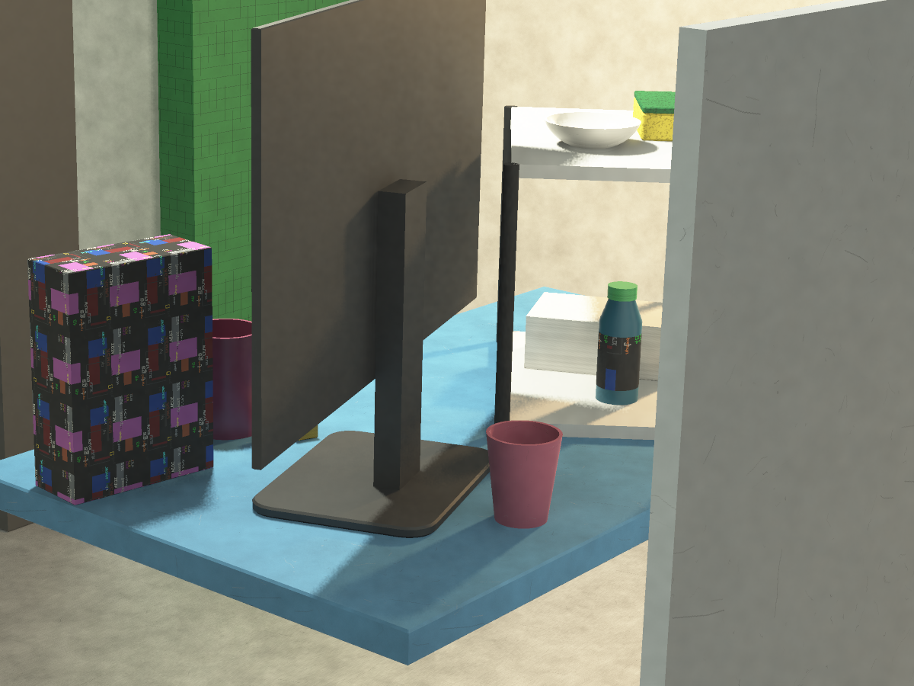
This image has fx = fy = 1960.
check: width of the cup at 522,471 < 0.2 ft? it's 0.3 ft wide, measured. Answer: No.
